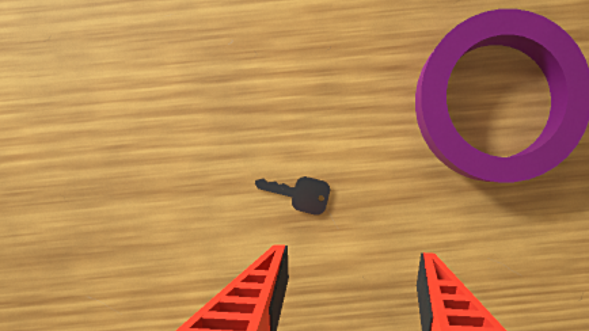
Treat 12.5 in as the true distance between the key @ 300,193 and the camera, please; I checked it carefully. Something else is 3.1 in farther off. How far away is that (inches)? 15.6
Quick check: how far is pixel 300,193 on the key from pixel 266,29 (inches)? 4.4
